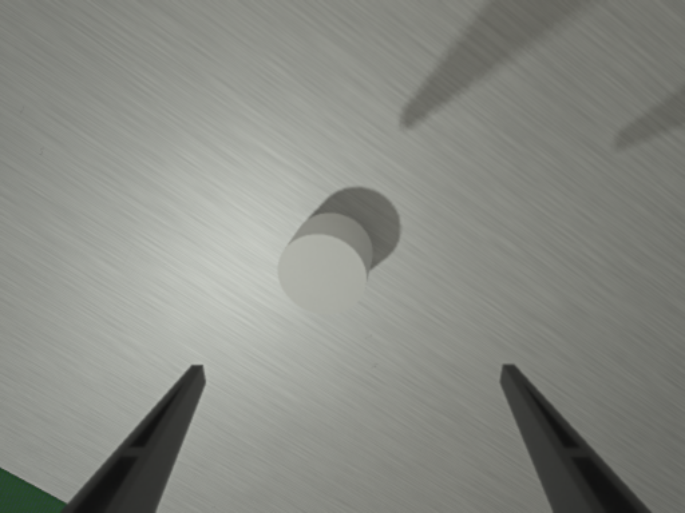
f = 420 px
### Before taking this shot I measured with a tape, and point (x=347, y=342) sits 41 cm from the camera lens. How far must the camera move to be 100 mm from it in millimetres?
310 mm

